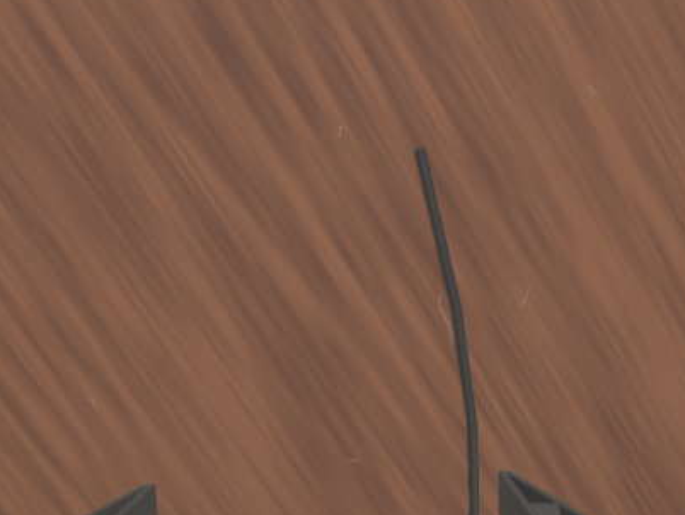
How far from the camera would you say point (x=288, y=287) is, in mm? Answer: 224
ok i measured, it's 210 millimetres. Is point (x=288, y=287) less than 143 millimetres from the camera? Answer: nope
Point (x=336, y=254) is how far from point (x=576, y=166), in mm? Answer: 92
